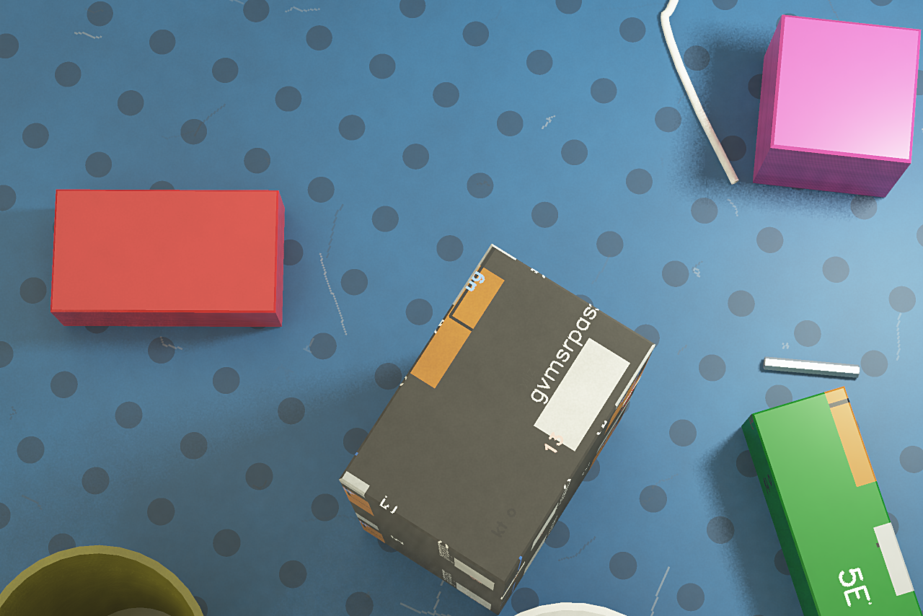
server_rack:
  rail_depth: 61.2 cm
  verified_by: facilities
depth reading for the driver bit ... 88.4 cm
